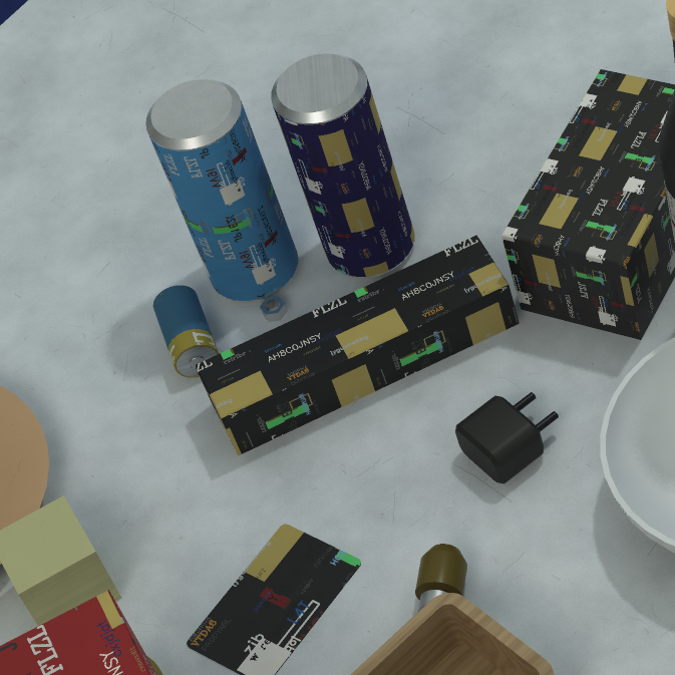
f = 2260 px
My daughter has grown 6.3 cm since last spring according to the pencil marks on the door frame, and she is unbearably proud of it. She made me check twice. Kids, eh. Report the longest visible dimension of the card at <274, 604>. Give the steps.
Distance from the camera ~ 117.5 cm
Edges: (224, 666), (322, 541)
Span in the image = sqrt((322 - 224)**2 + (666 - 541)**2) = 159 px
Physical span = distance from the camera * span in the image / focal length = 117.5 * 159 / 2260 = 8.3 cm
